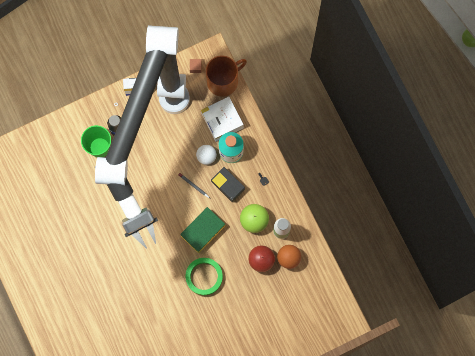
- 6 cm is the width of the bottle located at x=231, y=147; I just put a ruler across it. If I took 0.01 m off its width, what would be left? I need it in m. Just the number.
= 0.05
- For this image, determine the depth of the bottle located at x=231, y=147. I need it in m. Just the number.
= 3.19
